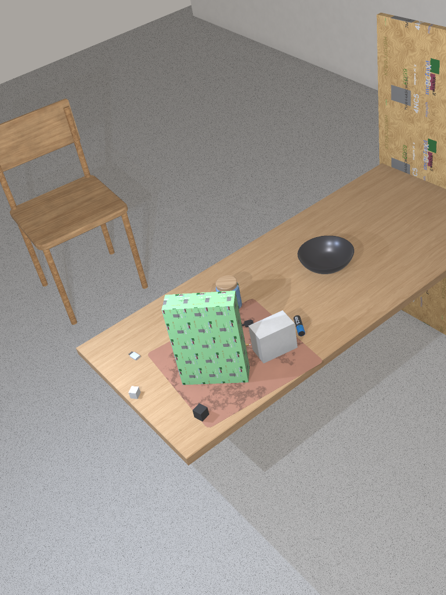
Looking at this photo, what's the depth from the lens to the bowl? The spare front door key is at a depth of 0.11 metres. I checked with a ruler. Somewhere near 2.32 metres.
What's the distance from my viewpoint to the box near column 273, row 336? 1.95 metres from the camera.
